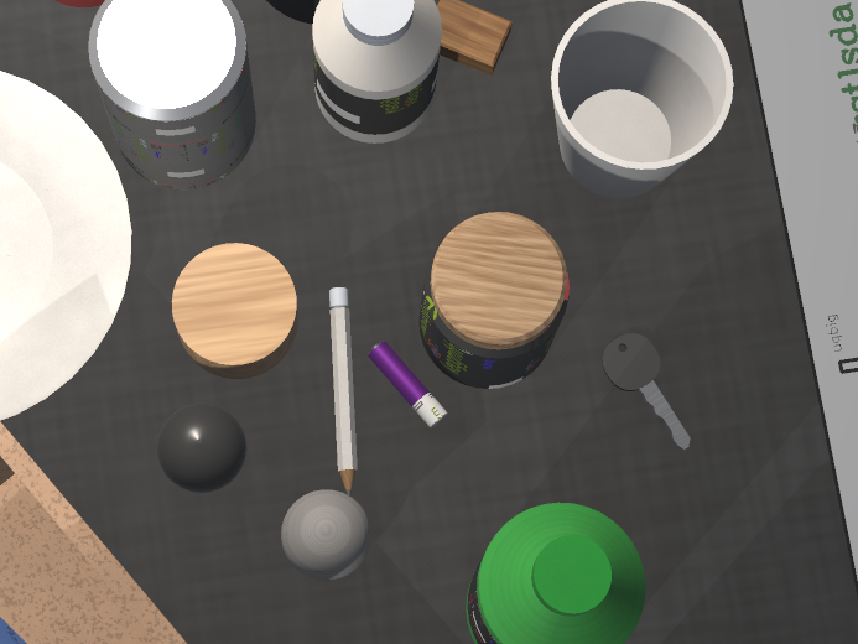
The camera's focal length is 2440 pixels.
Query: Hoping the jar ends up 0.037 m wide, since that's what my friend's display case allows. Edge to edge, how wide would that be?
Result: approximately 0.062 m
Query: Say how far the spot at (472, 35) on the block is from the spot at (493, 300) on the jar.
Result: approximately 0.166 m
